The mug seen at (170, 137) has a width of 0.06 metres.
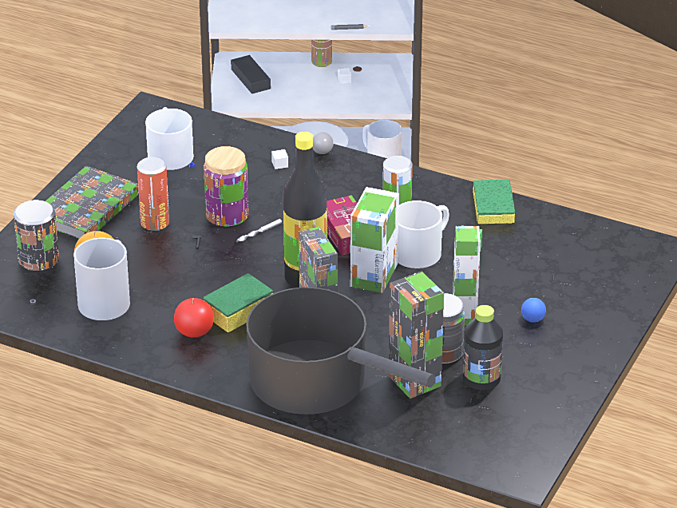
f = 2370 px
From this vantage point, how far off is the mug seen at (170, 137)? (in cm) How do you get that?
True span = 6.0 cm (from the question)
Edge pixels: (147, 139), (192, 137)
Span in pixels = sqrt((192 - 147)**2 + (139 - 137)**2) = 45 px
Depth = focal length * true span / span in pixels = 2370 * 6.0 / 45 = 316.0 cm
